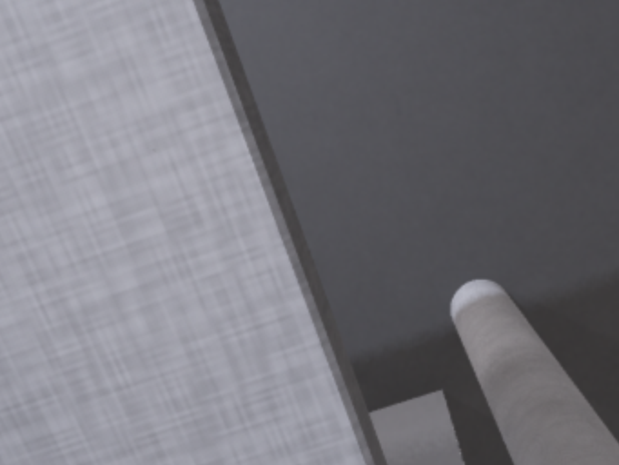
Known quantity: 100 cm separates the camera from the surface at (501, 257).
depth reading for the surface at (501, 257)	100 cm
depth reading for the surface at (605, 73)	95 cm
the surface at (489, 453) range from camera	105 cm
